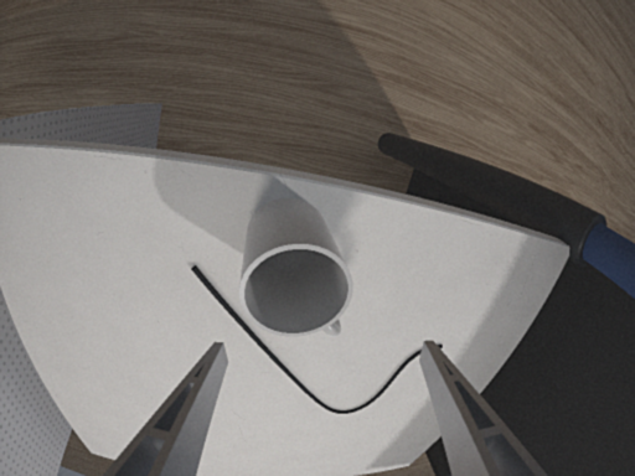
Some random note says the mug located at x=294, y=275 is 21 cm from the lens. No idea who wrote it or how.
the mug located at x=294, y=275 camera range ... 24.9 cm
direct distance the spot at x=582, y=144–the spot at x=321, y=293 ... 204.7 cm
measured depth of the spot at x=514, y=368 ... 54.2 cm
